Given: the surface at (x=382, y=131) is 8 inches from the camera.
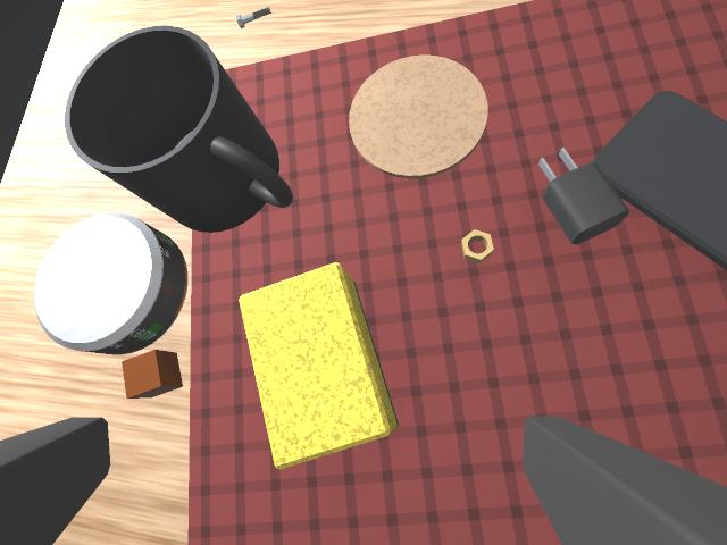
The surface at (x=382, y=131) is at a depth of 8 inches.
